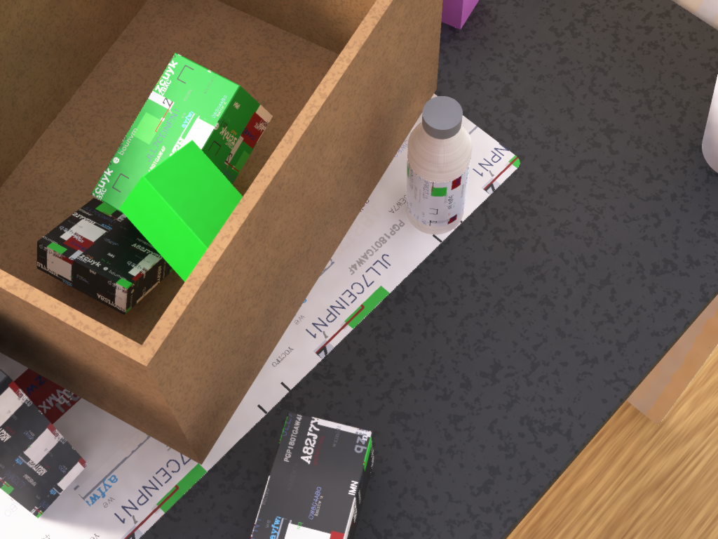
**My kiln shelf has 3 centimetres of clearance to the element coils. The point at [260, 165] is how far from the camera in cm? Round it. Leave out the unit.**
98

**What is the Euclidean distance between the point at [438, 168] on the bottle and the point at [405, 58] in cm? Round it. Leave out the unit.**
10

